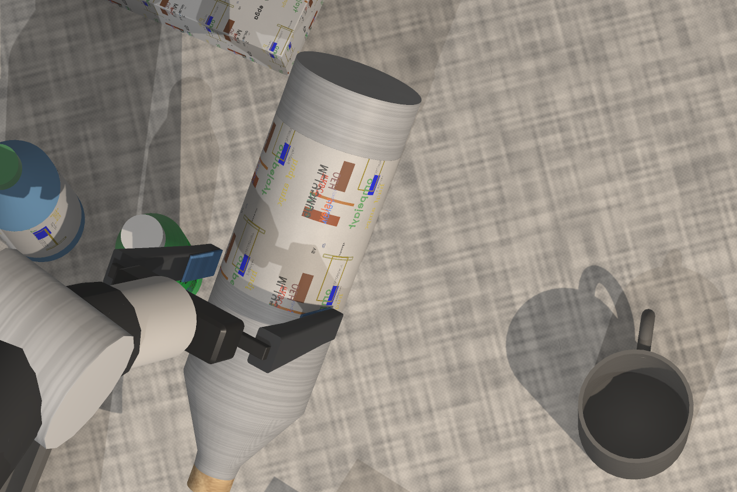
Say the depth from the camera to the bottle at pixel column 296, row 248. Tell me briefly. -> That's 1.76 metres.
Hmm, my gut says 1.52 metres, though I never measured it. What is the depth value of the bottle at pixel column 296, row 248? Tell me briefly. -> 1.76 metres, roughly.
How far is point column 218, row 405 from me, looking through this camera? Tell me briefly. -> Roughly 1.79 metres from the viewpoint.
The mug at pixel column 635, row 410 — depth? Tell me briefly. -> The depth is 1.96 metres.
